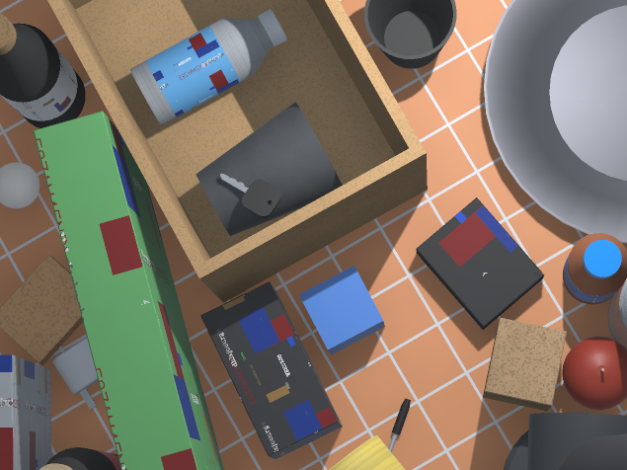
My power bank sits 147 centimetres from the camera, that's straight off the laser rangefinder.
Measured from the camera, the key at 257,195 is 160 centimetres away.
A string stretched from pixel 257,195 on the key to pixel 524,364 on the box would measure 26 centimetres.
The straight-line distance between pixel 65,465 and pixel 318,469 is 28 centimetres.
